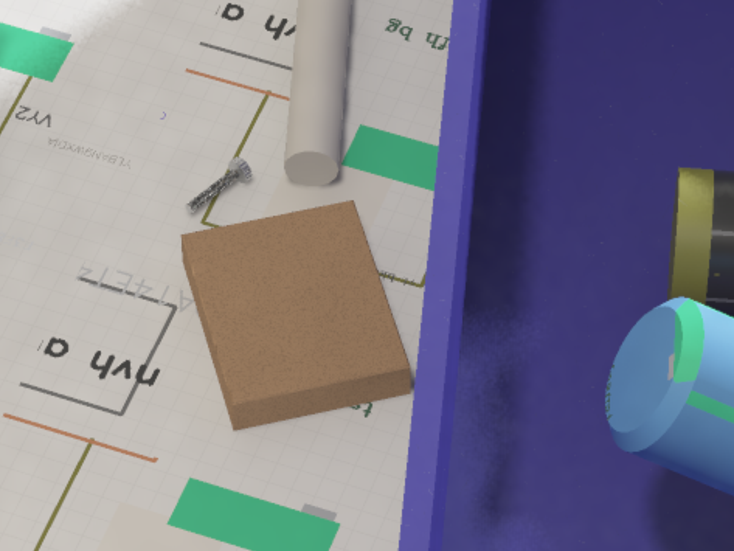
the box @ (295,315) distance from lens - 1.6 meters
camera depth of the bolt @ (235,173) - 1.67 meters
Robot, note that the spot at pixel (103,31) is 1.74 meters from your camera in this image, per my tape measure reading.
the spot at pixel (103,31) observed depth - 1.74 meters
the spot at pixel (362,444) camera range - 1.59 meters
